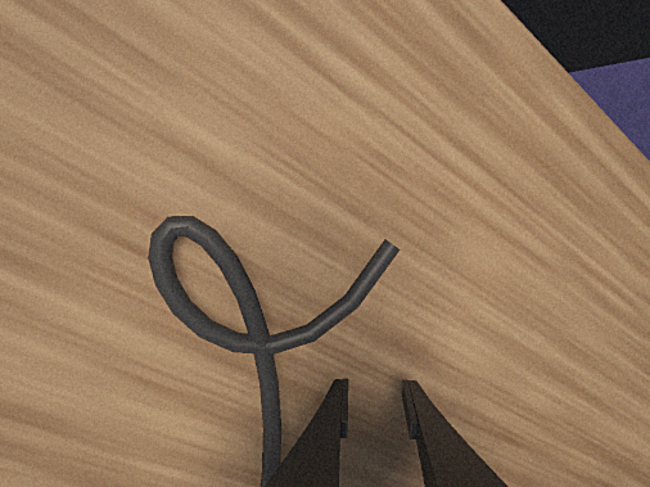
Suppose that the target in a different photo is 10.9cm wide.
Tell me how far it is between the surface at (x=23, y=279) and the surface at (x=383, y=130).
Looks like 11.8cm.
